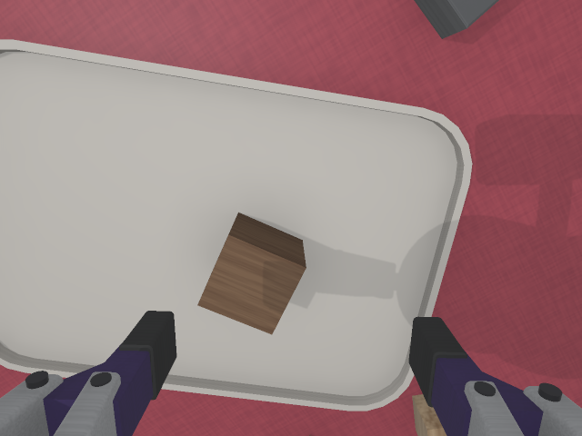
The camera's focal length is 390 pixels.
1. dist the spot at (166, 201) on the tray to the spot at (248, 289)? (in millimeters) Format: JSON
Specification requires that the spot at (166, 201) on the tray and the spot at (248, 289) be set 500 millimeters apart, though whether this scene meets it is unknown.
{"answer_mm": 76}
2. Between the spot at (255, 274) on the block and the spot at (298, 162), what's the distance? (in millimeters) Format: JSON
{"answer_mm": 71}
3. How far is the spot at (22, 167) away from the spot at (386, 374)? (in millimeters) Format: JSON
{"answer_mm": 262}
